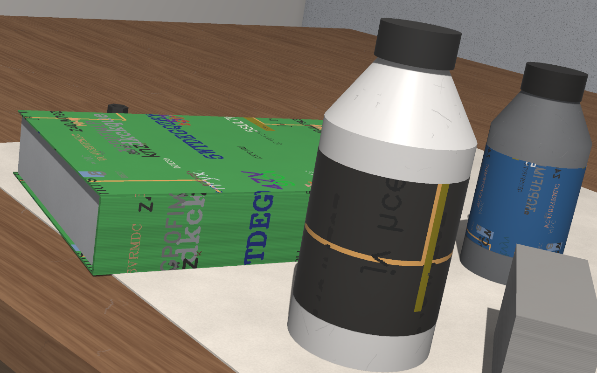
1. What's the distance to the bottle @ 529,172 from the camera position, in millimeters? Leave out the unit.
425
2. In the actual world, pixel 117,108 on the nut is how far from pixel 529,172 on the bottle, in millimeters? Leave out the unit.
325
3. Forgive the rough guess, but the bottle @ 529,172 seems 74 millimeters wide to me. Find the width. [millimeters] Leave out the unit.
49
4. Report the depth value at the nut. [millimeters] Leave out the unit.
639
